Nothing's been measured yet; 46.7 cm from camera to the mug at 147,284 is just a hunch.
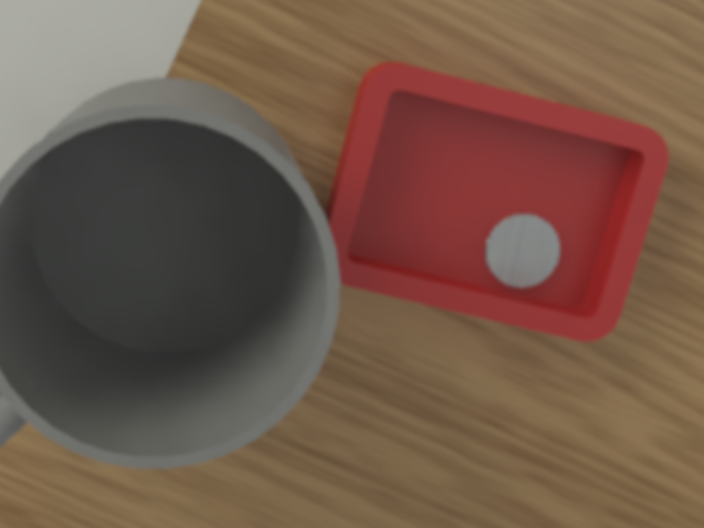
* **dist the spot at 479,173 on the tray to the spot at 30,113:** 14 cm
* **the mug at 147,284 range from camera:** 35.9 cm
